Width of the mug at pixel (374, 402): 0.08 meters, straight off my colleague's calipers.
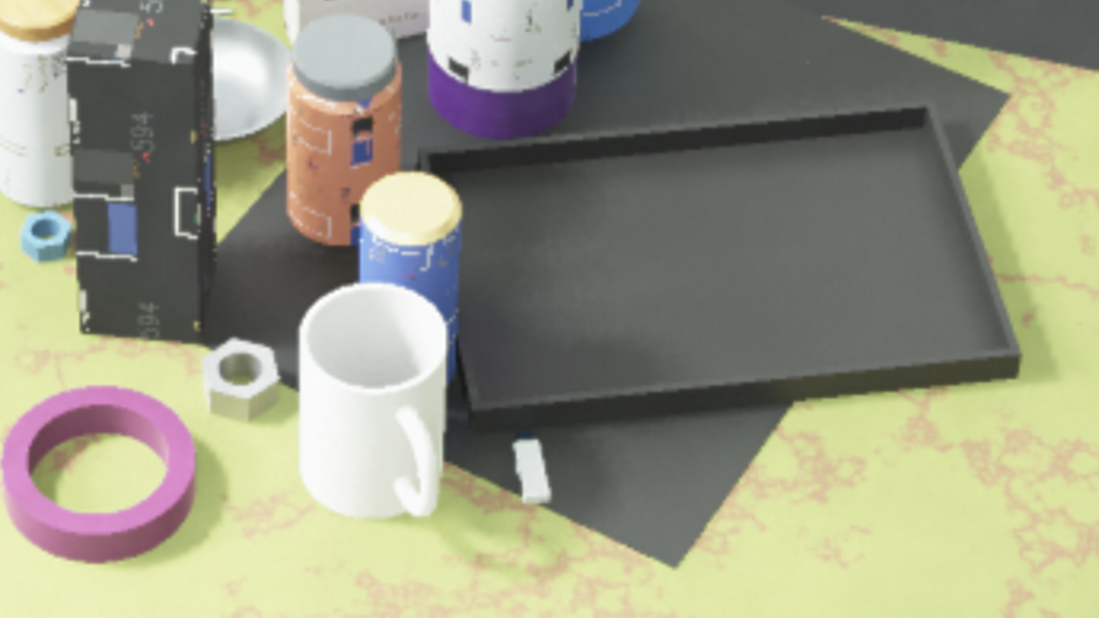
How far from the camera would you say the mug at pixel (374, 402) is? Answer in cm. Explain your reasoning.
Real size ≈ 8.0 cm, as given
Edges: (301, 401), (444, 401)
Size in pixels = 444 - 301 = 143 px
Focal length ≈ 4130 px
Depth = focal length * real size / size in pixels = 4130 * 8.0 / 143 = 231.0 cm
